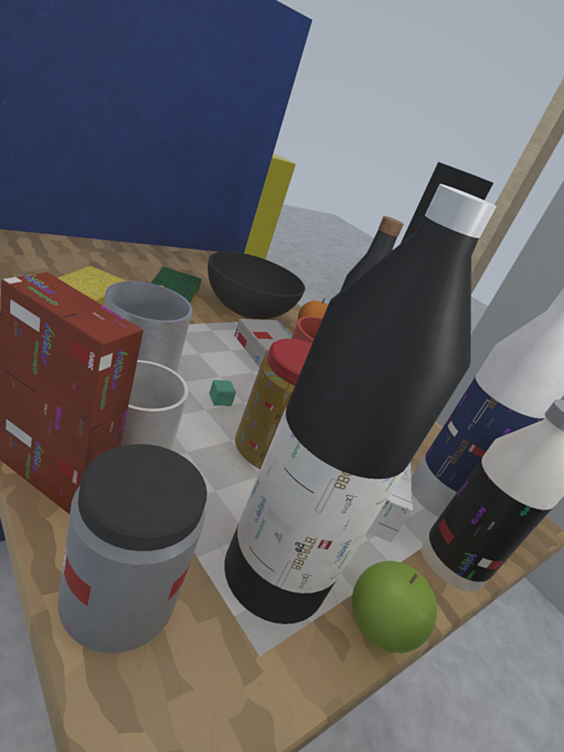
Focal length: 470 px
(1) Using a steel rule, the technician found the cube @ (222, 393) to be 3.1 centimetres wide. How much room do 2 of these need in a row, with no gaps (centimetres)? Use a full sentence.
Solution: It works out to 6.2 centimetres.
